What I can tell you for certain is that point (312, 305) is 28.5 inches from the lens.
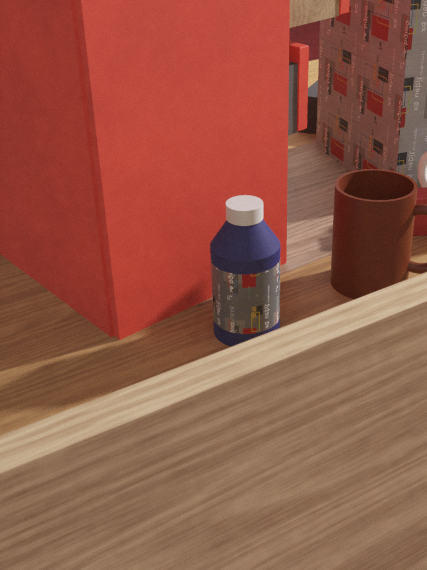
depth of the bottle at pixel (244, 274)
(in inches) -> Approximately 24.9 inches
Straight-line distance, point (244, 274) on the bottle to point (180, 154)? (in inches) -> Approximately 4.4 inches
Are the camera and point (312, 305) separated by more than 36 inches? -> No
